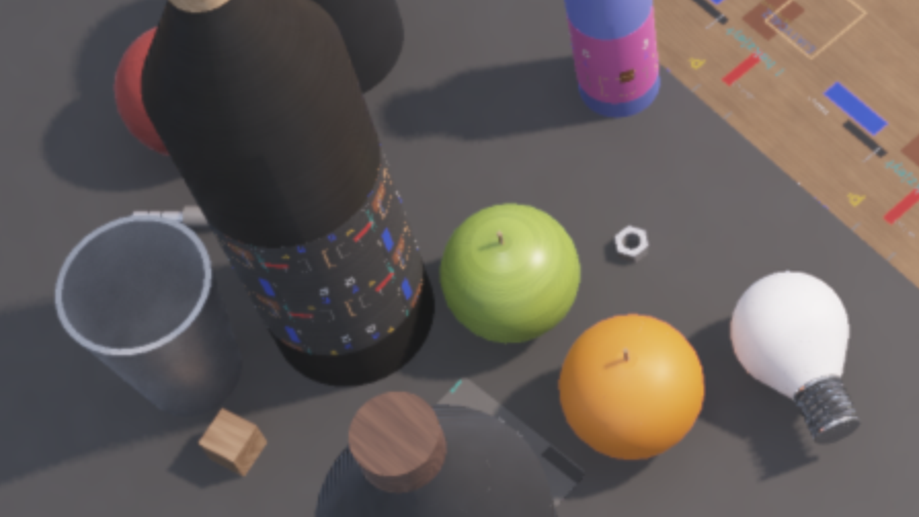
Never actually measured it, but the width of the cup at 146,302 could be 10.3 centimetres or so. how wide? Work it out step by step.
Distance from the camera: about 90.5 cm
Edges: (86, 237), (234, 385)
Size in pixels = sqrt((234 - 86)^2 + (385 - 237)^2) = 209 px
Focal length: about 1790 px
Physical size = distance from the camera * size in pixels / focal length = 90.5 * 209 / 1790 = 10.6 cm
